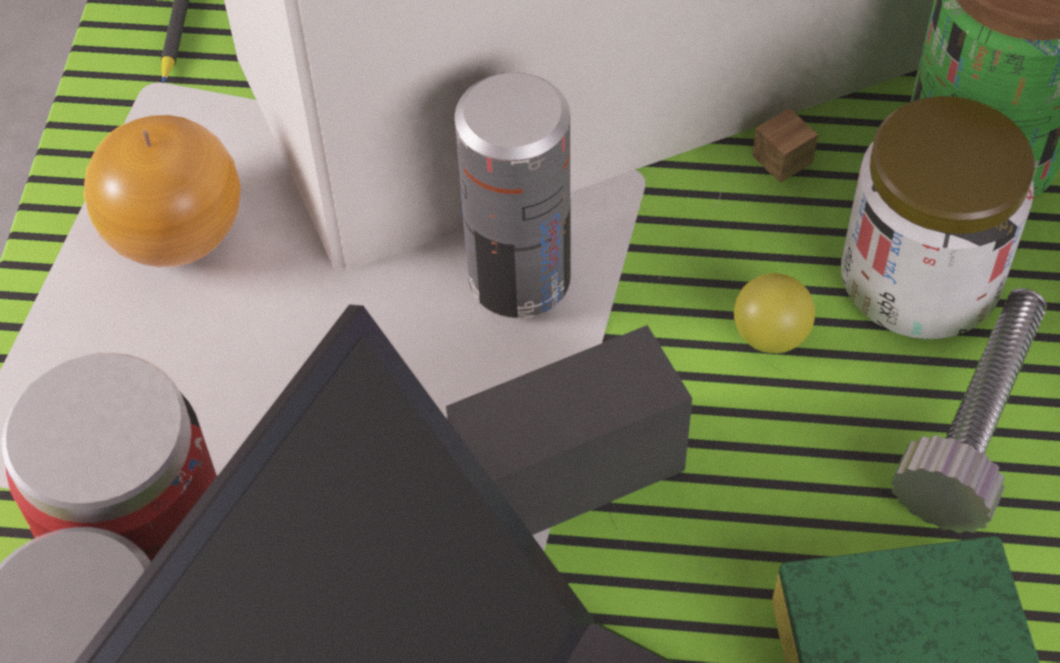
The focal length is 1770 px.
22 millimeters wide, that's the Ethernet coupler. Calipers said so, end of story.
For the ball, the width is 39 millimeters.
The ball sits 863 millimeters from the camera.
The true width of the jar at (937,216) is 80 millimeters.
